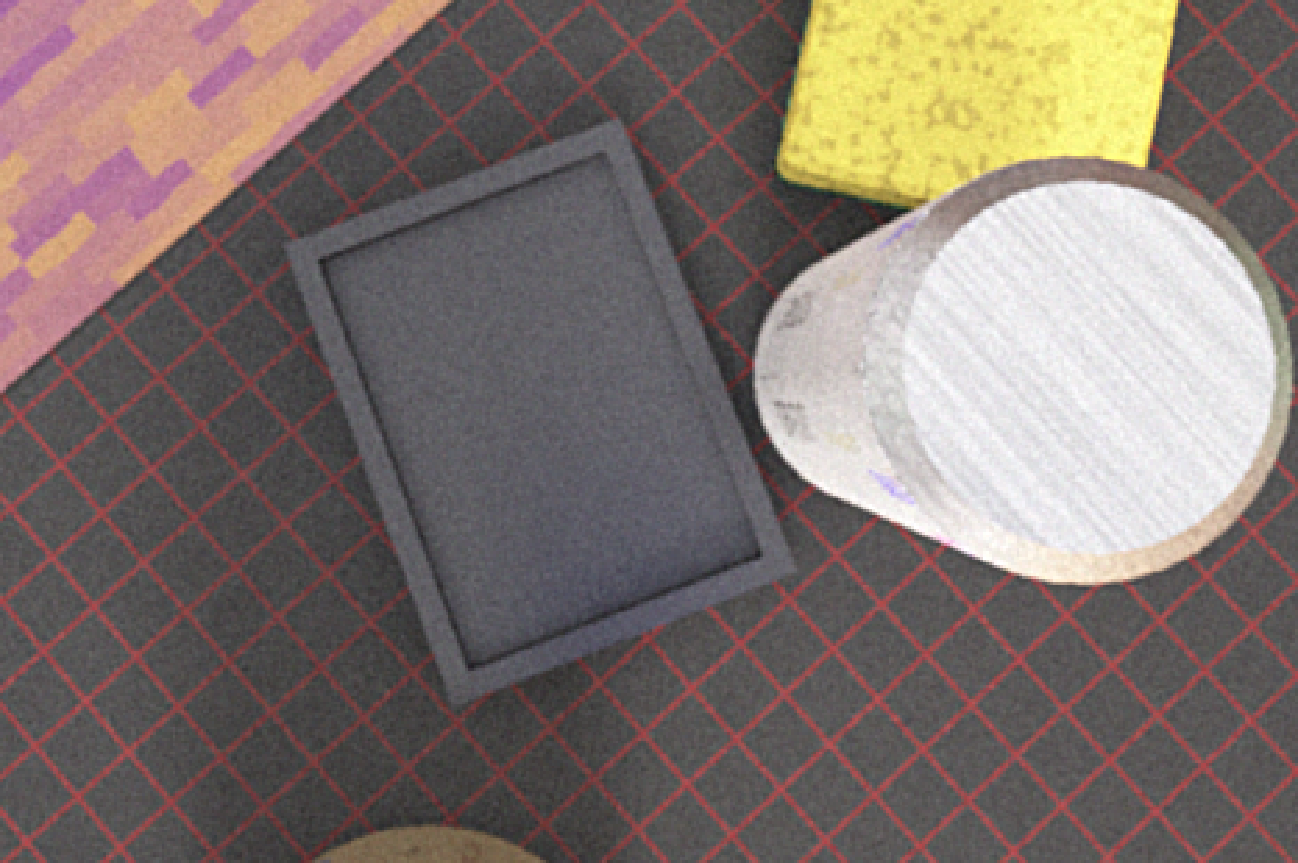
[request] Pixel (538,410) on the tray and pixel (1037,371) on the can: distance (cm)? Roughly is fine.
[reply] 15 centimetres
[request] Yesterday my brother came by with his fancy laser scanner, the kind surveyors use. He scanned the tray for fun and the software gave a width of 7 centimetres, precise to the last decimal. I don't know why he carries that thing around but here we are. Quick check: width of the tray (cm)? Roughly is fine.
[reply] 7 centimetres
